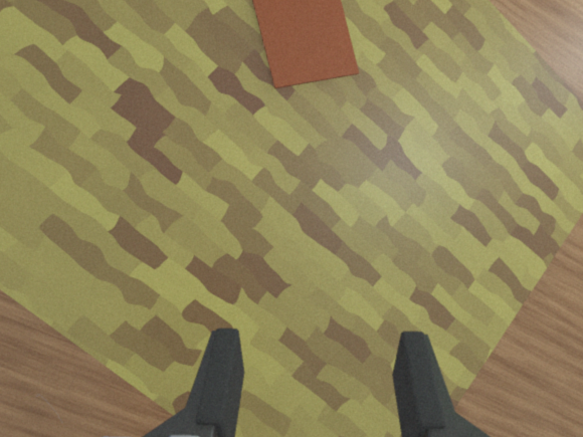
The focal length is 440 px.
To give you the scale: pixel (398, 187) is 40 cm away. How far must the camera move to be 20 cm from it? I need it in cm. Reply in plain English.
Going by the figure you gave, it's 20 cm.
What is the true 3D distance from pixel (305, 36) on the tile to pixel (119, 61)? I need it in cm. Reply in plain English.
It comes to 16 cm.
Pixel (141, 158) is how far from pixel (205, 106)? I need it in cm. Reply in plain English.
7 cm
